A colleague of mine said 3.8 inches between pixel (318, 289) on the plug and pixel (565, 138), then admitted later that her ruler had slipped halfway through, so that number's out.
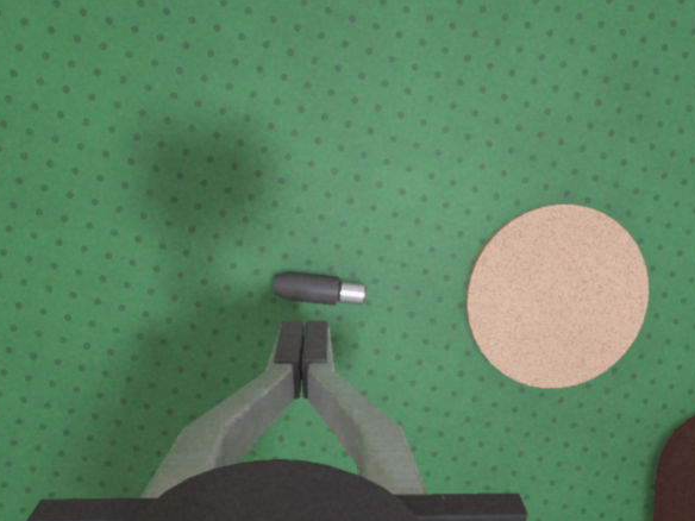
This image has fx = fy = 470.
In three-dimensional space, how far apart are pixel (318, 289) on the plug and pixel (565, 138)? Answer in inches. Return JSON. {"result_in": 5.6}
